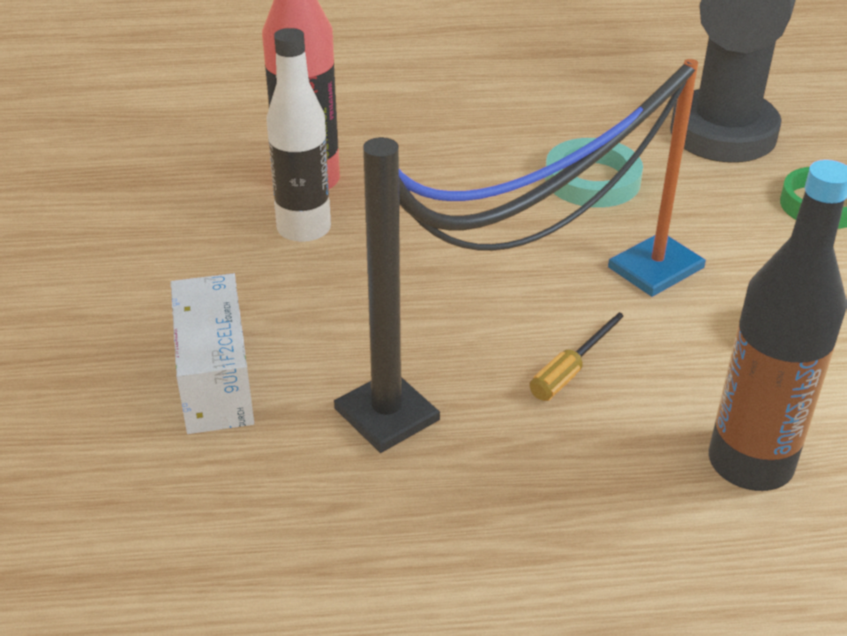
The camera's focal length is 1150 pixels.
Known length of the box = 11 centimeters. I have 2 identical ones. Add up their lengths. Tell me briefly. That comes to 22 centimeters.
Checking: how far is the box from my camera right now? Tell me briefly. 74.1 centimeters from the camera.
